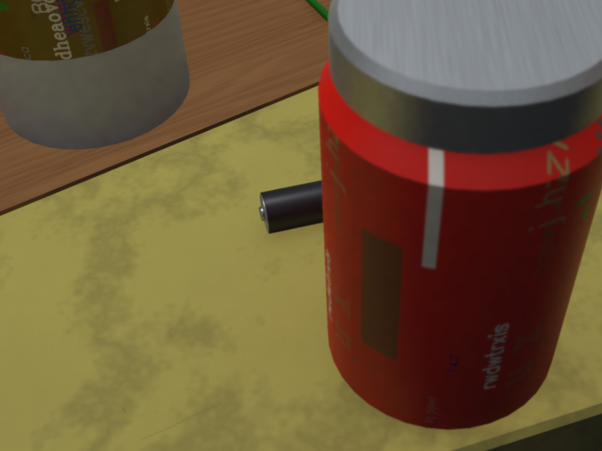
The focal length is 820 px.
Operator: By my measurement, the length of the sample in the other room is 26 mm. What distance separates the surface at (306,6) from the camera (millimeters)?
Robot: Estimated at 379 mm.
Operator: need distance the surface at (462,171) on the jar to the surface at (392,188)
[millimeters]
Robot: I get 15 mm.
